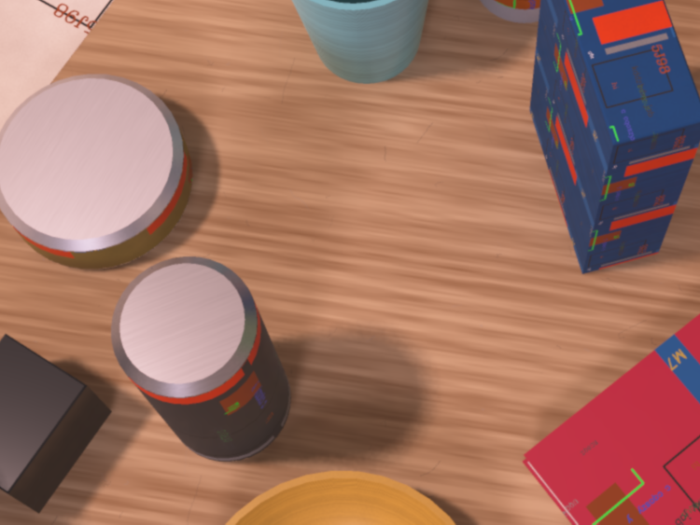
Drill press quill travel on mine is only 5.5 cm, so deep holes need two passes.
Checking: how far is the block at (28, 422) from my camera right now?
64.3 cm
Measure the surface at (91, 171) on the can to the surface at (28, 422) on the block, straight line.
11.7 cm
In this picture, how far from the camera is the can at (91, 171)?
70.3 cm
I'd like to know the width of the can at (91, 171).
8.3 cm
